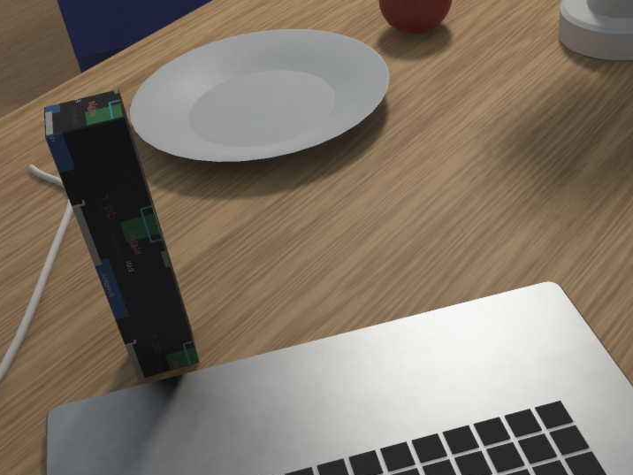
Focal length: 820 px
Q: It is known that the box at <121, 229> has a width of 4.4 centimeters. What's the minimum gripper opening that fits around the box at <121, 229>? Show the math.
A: True span ~ 4.4 cm, as given
So the width is 4.4 cm.
